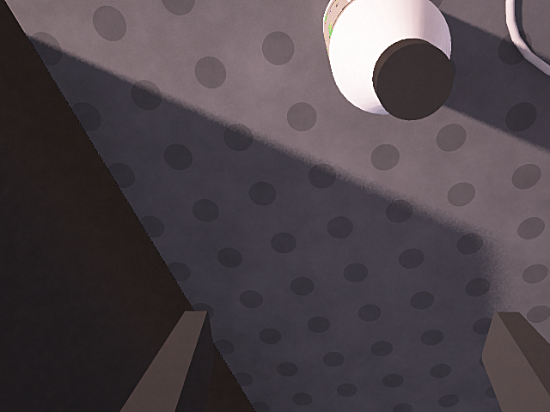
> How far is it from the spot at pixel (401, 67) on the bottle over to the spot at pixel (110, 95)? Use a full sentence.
The distance from the spot at pixel (401, 67) on the bottle to the spot at pixel (110, 95) is 28.2 centimeters.
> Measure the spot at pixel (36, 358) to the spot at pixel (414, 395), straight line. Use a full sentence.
The Euclidean distance from the spot at pixel (36, 358) to the spot at pixel (414, 395) measures 42.5 centimeters.
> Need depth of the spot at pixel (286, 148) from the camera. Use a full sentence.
The range from the camera to the spot at pixel (286, 148) is 38.2 centimeters.
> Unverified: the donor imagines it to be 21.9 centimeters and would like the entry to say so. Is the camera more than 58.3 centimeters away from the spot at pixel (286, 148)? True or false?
false
